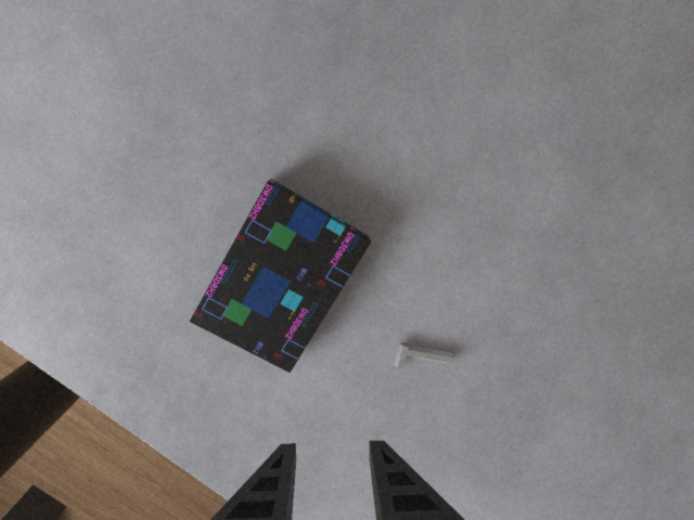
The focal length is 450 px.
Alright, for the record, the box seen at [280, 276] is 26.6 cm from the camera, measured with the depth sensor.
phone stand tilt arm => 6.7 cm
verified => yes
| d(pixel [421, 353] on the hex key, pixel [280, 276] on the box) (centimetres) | 10.9 |
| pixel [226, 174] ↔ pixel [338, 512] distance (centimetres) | 25.6 |
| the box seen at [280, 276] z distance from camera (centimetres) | 26.6 |
